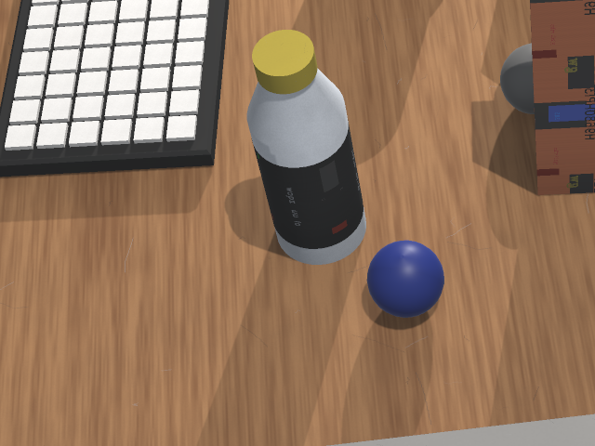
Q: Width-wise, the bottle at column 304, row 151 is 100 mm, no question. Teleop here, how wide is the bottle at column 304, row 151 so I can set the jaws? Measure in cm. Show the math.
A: True size: about 10.0 cm (from the question)
No estimate is needed, so the answer is 10.0 cm.
